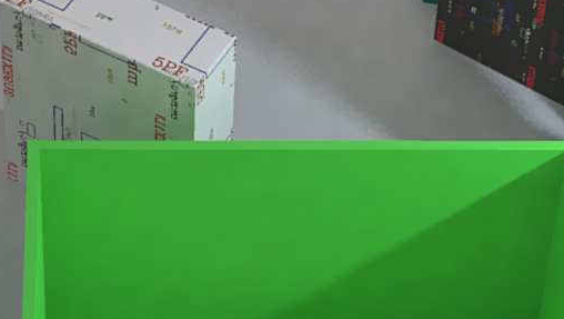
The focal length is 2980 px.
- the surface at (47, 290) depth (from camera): 2.16 metres
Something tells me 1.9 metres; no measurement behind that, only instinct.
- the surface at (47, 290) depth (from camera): 2.16 metres
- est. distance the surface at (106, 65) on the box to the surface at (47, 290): 0.17 metres
